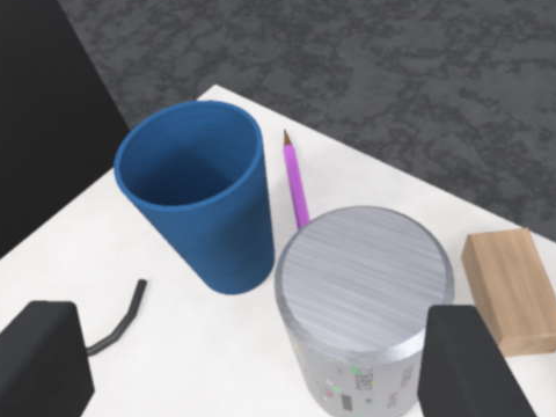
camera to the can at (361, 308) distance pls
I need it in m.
0.18 m
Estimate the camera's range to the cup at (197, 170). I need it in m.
0.301 m
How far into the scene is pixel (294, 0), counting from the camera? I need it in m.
2.029 m
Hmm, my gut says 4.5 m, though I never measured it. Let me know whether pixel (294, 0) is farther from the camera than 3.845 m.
no
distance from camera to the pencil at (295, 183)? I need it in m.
0.355 m
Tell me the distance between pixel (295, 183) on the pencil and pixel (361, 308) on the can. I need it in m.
0.185 m
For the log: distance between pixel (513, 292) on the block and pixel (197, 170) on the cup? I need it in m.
0.201 m
